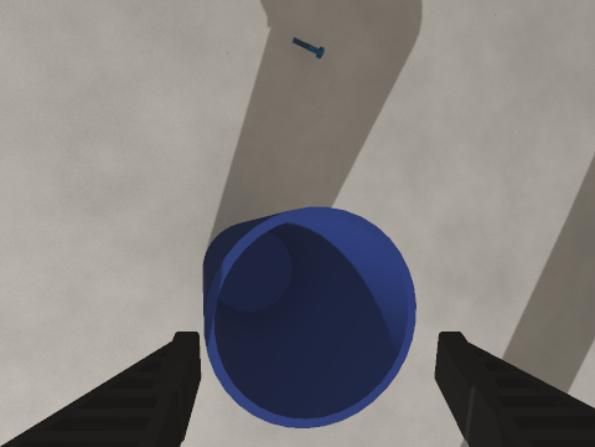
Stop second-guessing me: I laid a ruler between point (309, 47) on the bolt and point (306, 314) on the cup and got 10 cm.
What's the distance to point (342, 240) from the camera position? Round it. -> 14 cm
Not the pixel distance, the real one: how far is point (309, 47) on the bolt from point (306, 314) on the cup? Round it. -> 10 cm
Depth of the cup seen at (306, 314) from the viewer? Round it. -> 17 cm
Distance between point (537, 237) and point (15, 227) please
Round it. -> 21 cm
